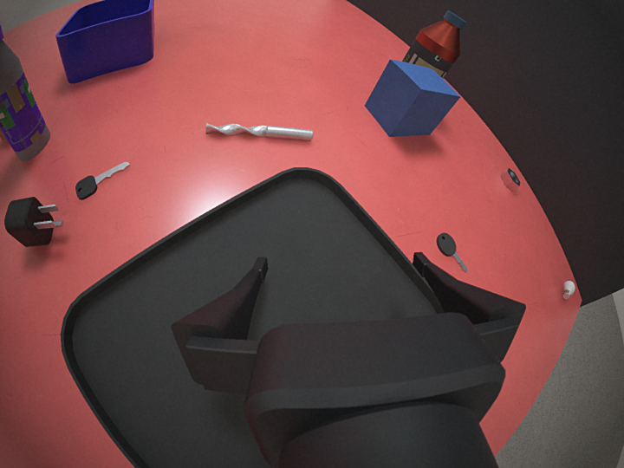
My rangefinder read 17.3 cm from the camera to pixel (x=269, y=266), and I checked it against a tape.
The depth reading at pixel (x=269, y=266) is 17.3 cm.
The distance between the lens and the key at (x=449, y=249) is 22.9 cm.
